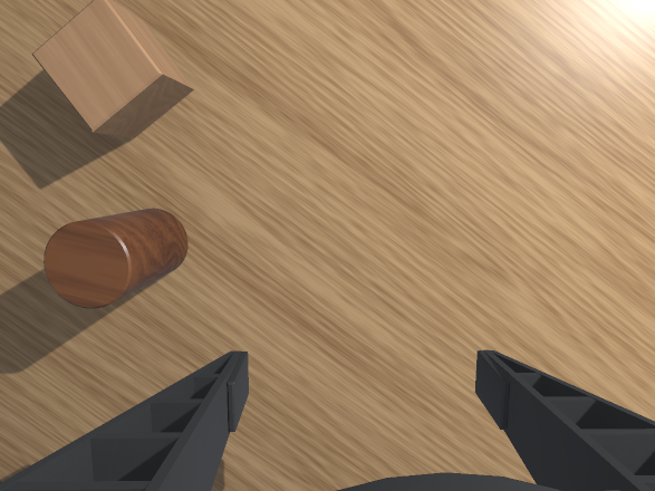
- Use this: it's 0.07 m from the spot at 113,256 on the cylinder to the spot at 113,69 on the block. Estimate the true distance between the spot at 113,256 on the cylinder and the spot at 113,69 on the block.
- You said it's 0.07 m.
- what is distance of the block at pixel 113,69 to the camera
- The camera is 0.178 m from the block at pixel 113,69.
